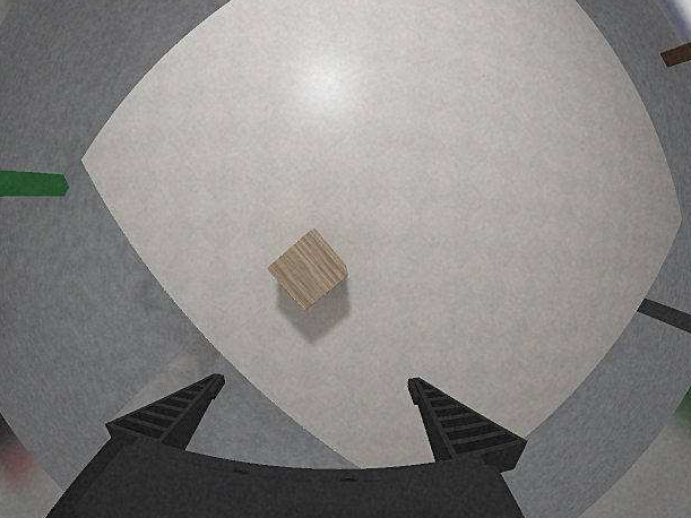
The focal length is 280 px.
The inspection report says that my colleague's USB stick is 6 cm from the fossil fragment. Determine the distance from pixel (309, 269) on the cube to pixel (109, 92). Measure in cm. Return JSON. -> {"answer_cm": 144.8}
